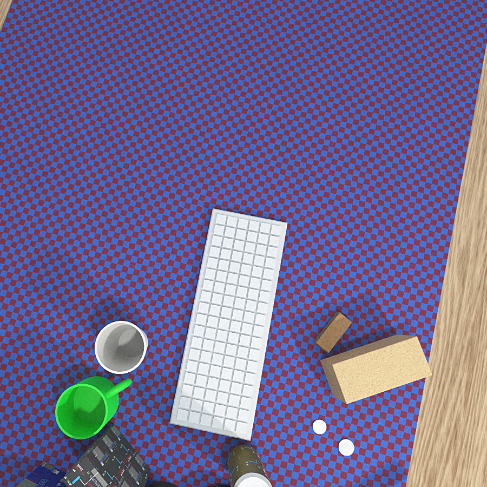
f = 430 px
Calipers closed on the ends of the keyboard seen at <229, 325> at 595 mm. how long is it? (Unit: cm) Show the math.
True span ≈ 59.5 cm (from the question)
No estimate is needed, so the answer is 59.5 cm.
